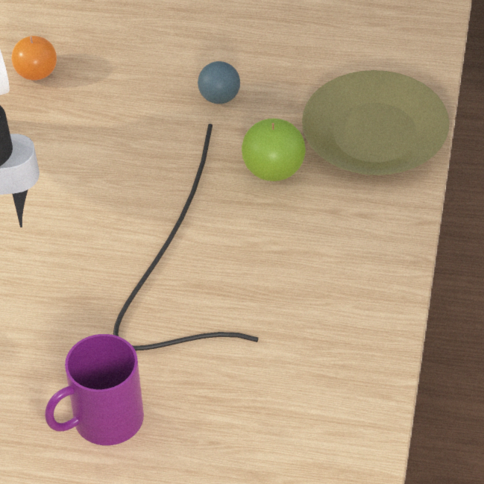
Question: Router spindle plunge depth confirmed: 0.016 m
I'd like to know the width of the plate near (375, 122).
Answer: 0.19 m

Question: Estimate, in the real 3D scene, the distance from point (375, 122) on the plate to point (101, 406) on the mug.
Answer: 0.61 m

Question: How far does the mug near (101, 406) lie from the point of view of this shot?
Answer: 2.05 m

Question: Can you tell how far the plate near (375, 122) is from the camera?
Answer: 2.43 m

